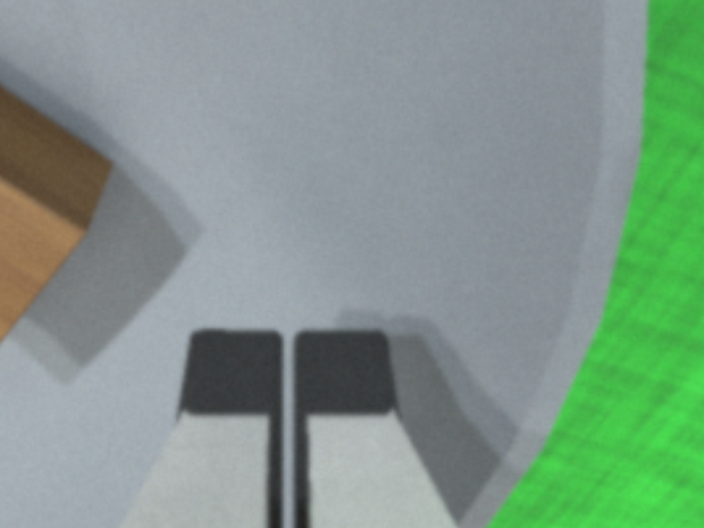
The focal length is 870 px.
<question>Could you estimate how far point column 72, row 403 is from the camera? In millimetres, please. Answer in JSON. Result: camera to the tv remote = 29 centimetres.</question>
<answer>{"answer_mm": 131}</answer>
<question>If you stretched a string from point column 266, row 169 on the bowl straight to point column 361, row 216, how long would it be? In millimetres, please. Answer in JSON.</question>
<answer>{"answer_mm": 16}</answer>
